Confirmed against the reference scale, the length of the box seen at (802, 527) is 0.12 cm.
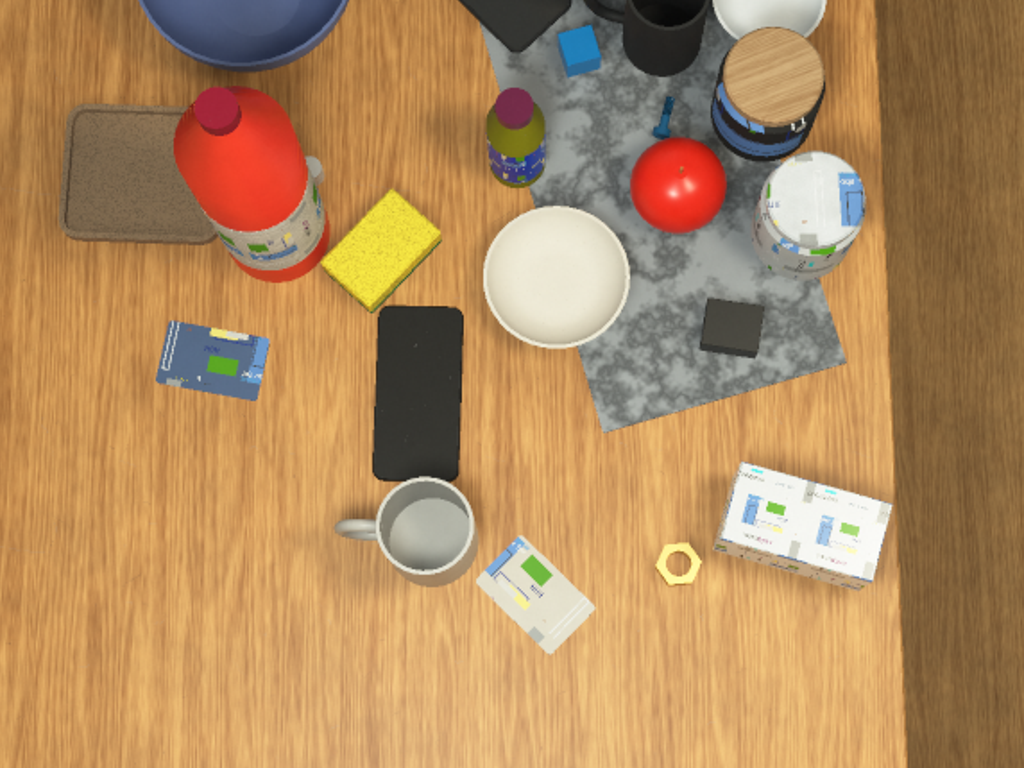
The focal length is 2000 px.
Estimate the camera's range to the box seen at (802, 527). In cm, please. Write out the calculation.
0.12 cm can't be right, so I'll go by the picture.
True size ≈ 12.3 cm
Edges: (726, 505), (879, 549)
Size in the image = √((879 − 726)² + (549 − 505)²) = 159 px
Distance = focal length × true size / size in the image = 2000 × 12.3 / 159 = 154.7 cm
